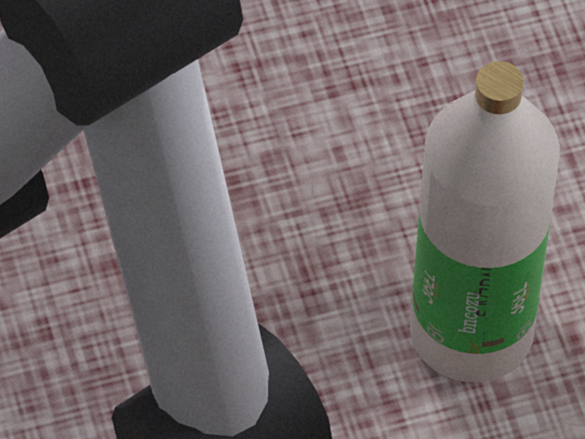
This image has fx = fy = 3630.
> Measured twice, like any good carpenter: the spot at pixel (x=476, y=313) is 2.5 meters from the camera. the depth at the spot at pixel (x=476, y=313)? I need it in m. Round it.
2.5
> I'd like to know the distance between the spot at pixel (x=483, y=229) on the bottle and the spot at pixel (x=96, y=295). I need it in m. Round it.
0.3
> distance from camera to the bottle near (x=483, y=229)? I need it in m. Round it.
2.4
